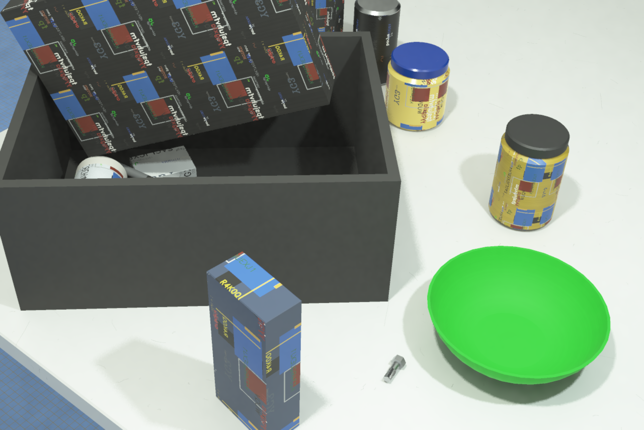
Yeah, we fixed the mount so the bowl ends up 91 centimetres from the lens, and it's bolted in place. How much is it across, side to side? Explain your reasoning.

Distance from the camera ≈ 91.0 cm (as stated)
Endpoints: (428, 290), (607, 341)
Span in pixels = √((607 − 428)² + (341 − 290)²) = 186 px
Focal length ≈ 890 px
Actual span = distance from the camera × span in pixels / focal length = 91.0 × 186 / 890 = 19.0 cm
